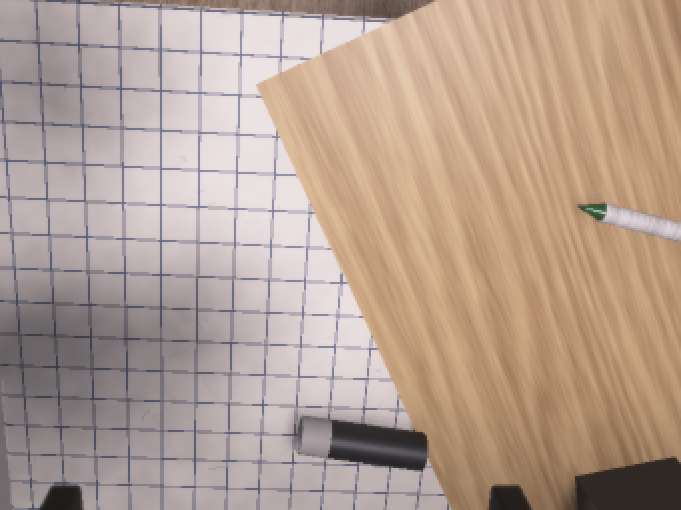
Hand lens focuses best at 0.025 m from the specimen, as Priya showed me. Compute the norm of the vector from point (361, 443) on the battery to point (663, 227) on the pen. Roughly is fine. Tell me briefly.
Around 0.19 m.
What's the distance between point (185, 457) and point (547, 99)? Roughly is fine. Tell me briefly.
Around 0.28 m.
